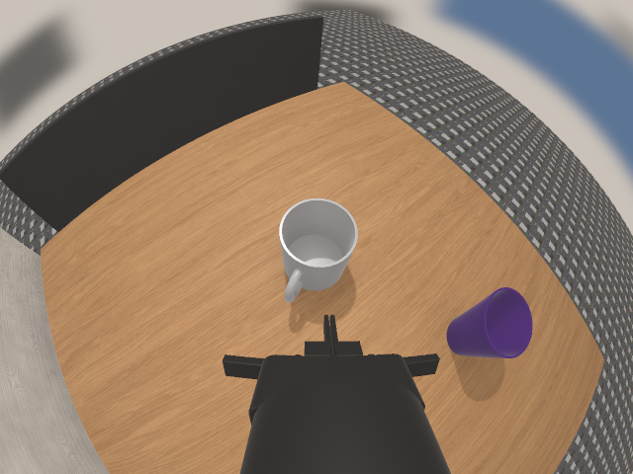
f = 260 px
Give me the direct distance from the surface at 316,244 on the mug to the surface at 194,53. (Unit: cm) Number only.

50.4

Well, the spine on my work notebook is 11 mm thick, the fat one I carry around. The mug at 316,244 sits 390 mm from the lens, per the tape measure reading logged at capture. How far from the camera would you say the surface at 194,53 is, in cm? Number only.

42.8

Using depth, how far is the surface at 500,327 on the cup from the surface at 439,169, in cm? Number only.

34.5

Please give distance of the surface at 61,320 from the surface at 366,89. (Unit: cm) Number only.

268.6

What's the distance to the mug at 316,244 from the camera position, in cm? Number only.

39

